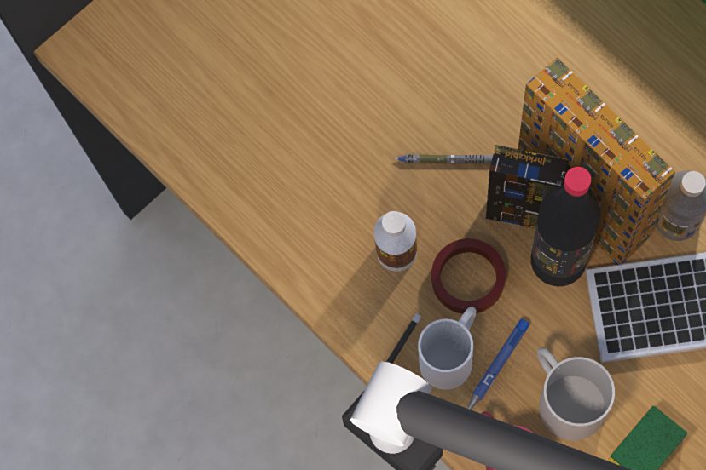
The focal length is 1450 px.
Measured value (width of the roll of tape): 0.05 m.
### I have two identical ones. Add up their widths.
0.1 m.

